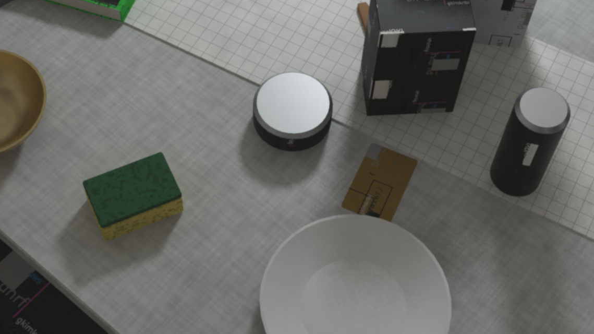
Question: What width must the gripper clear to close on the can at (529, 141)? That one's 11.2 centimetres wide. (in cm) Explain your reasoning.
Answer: Physical span = 11.2 cm (from the question)
No estimate is needed, so the answer is 11.2 cm.
